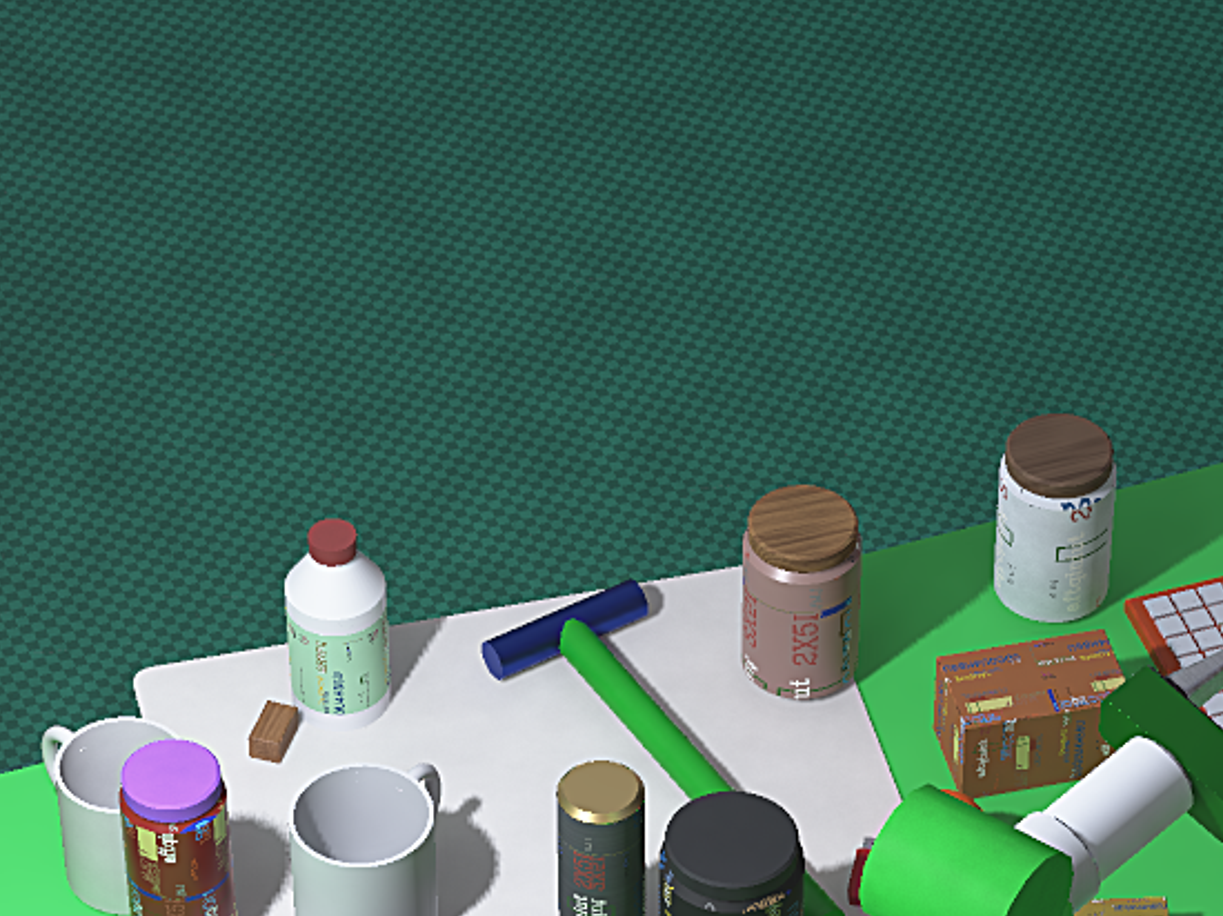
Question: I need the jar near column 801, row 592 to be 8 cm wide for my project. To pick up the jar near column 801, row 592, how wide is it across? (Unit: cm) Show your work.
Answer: Distance ≈ 361.5 cm
Edges: (742, 590), (860, 592)
Size in pixels = √((860 − 742)² + (592 − 590)²) = 118 px
Focal length ≈ 5720 px
Physical size = distance × size in pixels / focal length = 361.5 × 118 / 5720 = 7.5 cm
